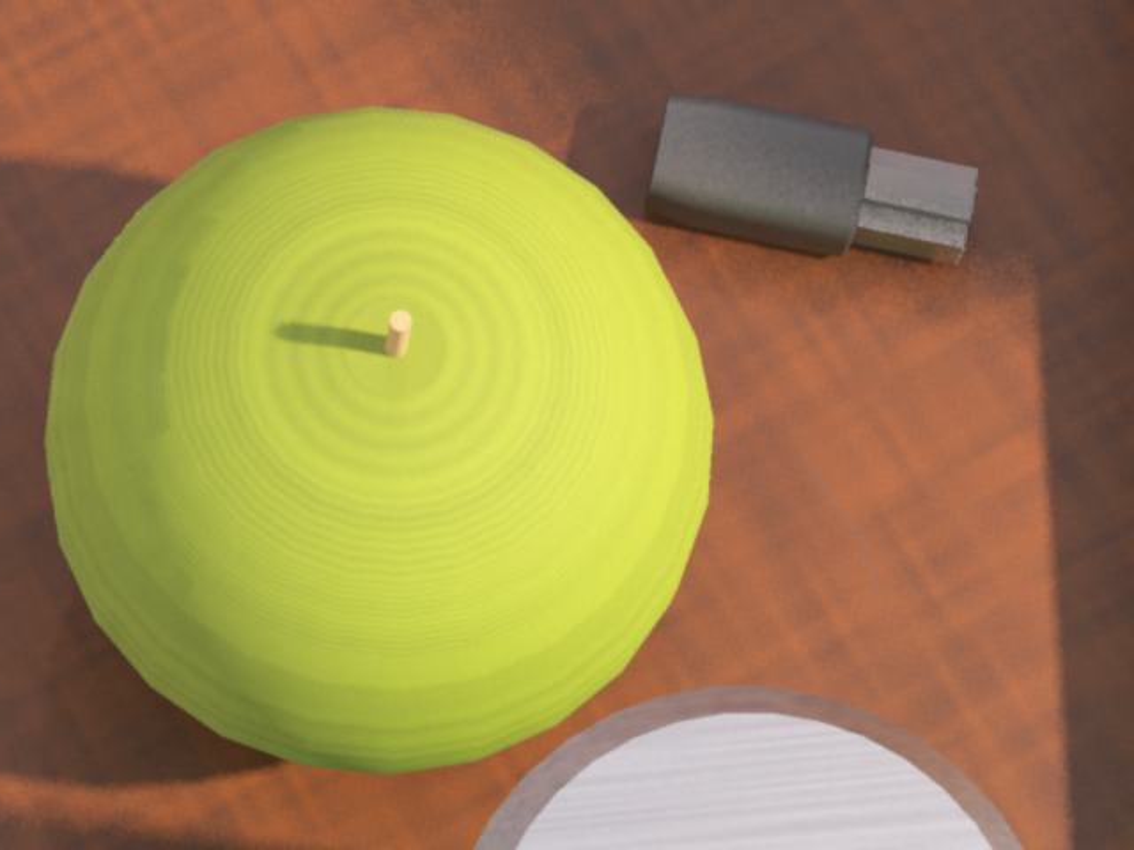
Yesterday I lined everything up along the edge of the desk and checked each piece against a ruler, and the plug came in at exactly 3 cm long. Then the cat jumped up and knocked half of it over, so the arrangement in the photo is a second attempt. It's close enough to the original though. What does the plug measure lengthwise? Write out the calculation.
Actual size = 3.0 cm (as stated)
So the length is 3.0 cm.
